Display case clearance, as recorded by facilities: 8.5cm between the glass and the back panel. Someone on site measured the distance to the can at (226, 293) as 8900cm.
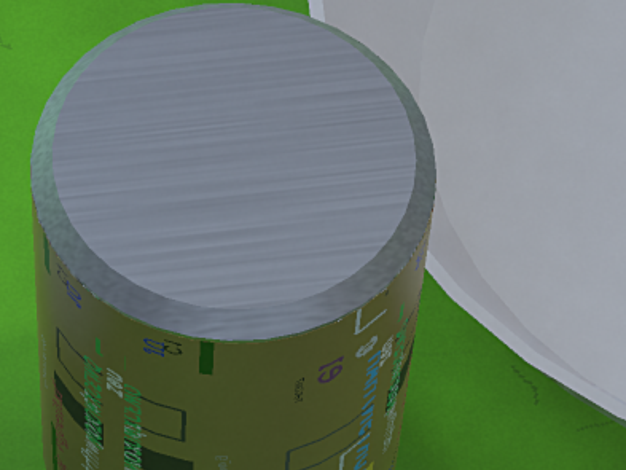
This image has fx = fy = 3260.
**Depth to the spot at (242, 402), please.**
59.2cm

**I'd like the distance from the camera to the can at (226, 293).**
That 8900cm doesn't fit this picture. I'd estimate 57.4cm.

